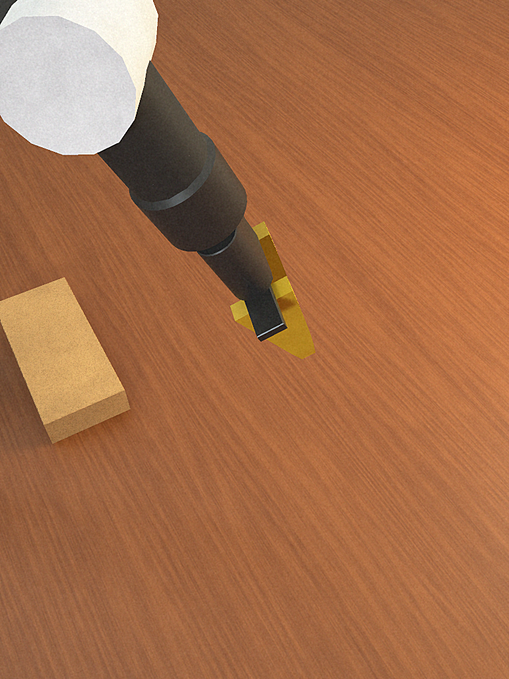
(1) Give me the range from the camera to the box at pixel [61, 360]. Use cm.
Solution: Approx. 75.8 cm
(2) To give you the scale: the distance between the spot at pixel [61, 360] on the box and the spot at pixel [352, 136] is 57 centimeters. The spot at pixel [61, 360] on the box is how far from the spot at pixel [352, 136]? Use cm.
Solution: 57 cm
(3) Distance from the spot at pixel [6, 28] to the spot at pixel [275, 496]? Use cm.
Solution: Approx. 50.3 cm
